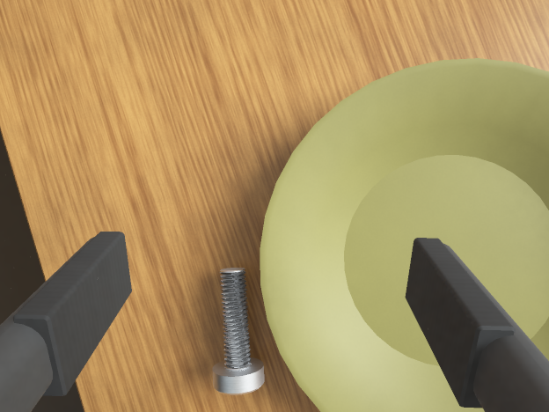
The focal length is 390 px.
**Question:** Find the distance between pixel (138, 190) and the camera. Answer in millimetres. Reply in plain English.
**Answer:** The camera sees pixel (138, 190) at a depth of 194 mm.

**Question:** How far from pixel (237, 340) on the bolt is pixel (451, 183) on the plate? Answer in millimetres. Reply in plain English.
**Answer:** Between pixel (451, 183) on the plate and pixel (237, 340) on the bolt, the distance is 118 mm.

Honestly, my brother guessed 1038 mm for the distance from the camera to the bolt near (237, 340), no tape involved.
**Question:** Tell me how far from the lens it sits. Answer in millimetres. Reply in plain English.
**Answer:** The scene depth at the bolt near (237, 340) is 173 mm.

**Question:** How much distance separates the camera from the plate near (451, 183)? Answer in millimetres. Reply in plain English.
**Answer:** The distance from the camera to the plate near (451, 183) is 178 mm.

